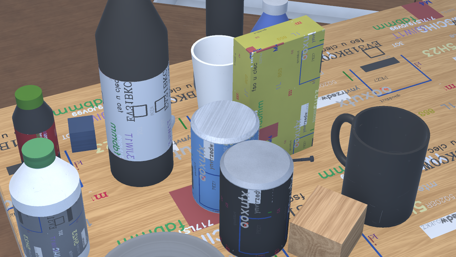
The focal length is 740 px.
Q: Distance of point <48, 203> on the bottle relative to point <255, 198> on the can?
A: 0.2 m
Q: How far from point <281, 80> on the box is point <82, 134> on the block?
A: 0.25 m
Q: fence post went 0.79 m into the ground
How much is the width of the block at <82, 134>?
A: 0.03 m
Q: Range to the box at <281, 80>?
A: 0.83 m
